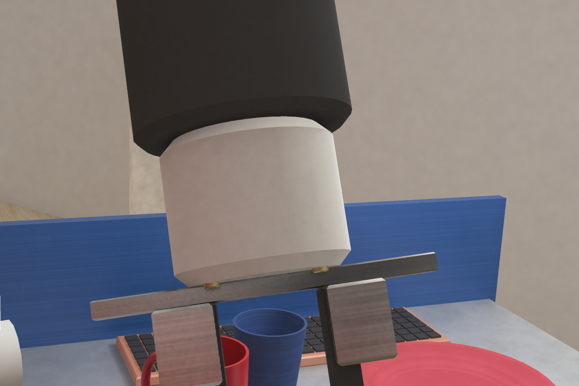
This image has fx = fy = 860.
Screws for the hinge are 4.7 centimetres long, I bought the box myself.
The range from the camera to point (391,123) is 325 centimetres.
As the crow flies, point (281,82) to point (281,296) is 100.9 centimetres.
